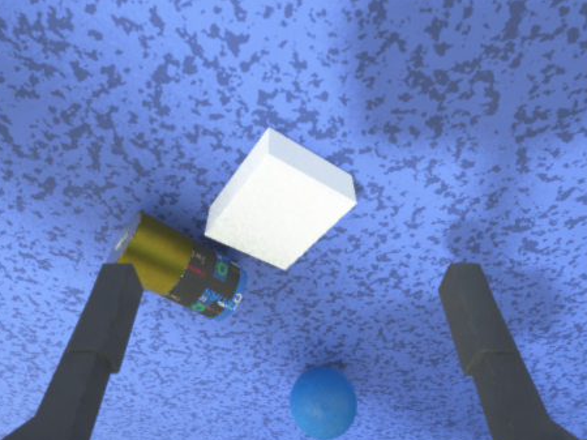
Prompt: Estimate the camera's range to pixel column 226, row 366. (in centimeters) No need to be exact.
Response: ~25 centimeters

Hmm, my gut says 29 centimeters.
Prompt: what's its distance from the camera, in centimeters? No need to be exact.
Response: ~25 centimeters

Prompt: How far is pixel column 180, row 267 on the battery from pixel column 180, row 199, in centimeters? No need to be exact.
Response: ~3 centimeters

